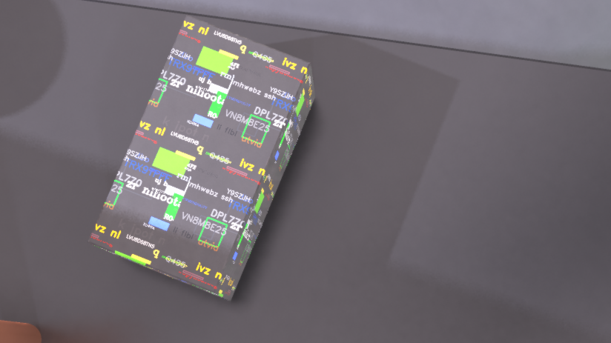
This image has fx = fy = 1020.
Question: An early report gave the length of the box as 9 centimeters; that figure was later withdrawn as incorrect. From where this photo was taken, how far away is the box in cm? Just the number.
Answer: 51.9

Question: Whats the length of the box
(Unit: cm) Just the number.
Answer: 12.9

